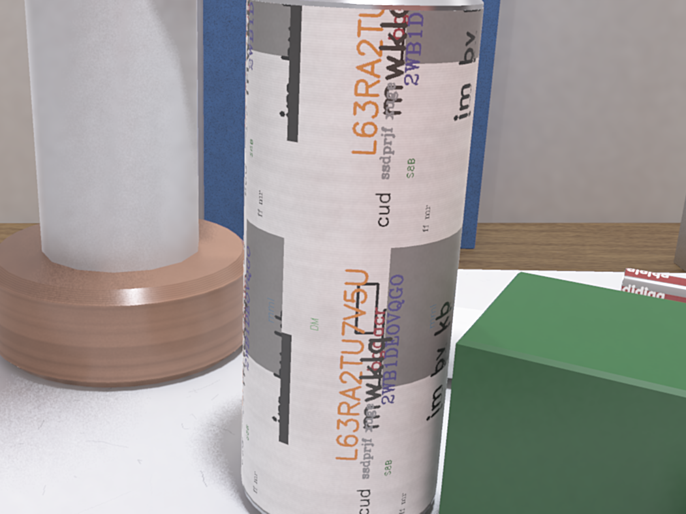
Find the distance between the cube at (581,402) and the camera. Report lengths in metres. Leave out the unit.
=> 0.194
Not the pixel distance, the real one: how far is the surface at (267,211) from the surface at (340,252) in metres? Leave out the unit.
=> 0.02
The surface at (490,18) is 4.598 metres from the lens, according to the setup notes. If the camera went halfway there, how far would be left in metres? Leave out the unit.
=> 2.299
